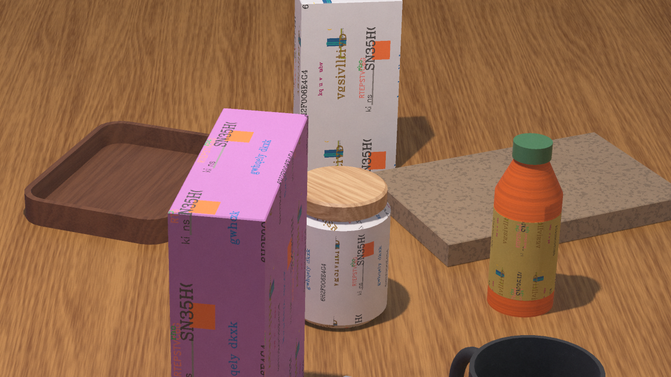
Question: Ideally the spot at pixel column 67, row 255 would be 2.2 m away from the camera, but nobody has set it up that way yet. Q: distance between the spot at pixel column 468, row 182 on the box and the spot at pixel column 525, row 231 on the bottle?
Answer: 0.21 m.

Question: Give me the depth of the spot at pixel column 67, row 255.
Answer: 1.36 m.

